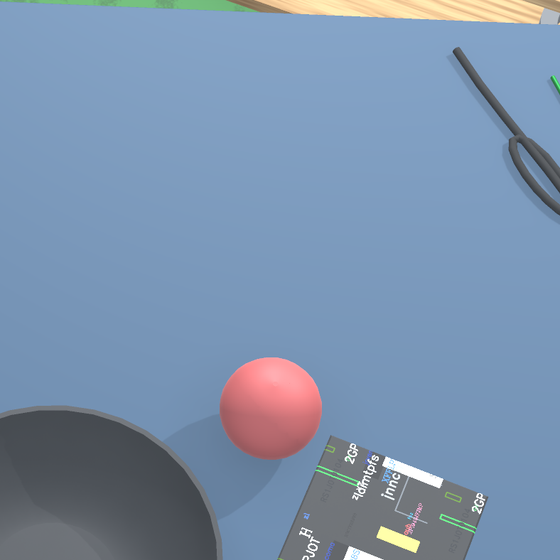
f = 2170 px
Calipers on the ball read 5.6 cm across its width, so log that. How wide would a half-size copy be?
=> 2.8 cm
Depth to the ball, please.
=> 118.1 cm
